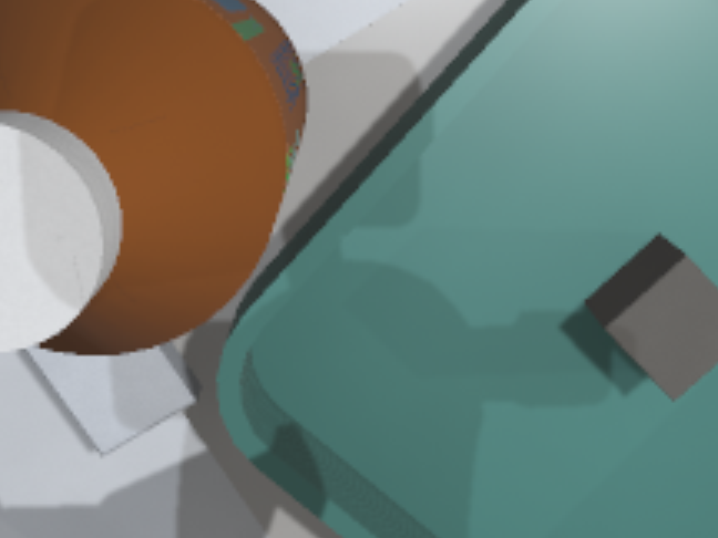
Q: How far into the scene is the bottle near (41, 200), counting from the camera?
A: Approx. 15 cm
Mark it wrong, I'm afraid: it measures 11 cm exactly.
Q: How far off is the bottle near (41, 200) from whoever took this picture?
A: 11 cm
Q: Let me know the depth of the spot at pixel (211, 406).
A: Approx. 26.9 cm
